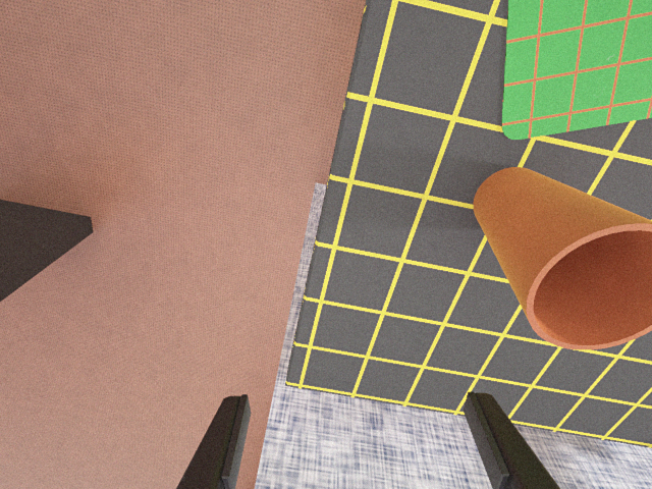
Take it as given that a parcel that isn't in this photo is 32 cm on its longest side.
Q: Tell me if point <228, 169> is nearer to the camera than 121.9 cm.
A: yep
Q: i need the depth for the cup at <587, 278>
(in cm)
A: 19.6
